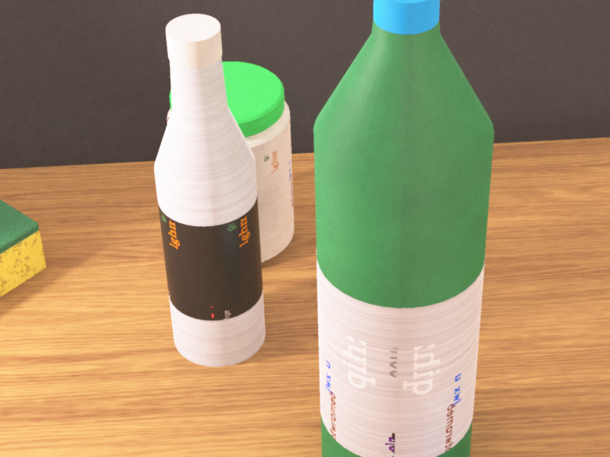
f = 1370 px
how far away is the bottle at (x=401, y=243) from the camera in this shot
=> The bottle at (x=401, y=243) sits 65.4 centimetres from the camera.
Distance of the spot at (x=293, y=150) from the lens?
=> Relative to the camera, the spot at (x=293, y=150) sits at a depth of 111.5 centimetres.
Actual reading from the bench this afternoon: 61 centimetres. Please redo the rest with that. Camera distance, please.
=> The spot at (x=293, y=150) sits 61 centimetres from the camera.
